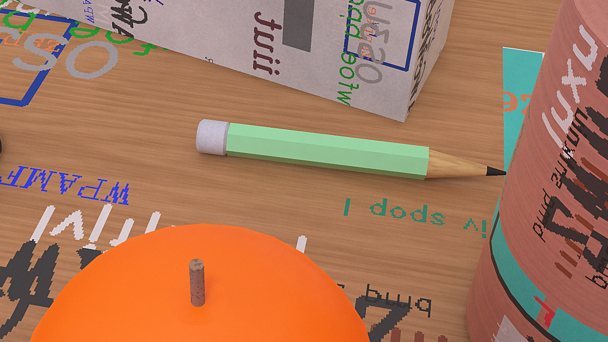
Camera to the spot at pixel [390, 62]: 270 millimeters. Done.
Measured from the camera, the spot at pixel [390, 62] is 270 millimeters away.
